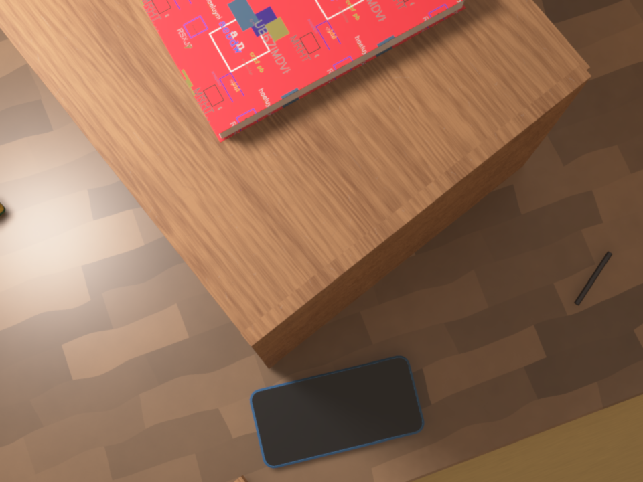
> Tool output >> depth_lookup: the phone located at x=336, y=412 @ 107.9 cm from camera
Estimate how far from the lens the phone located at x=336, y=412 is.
107.9 cm.
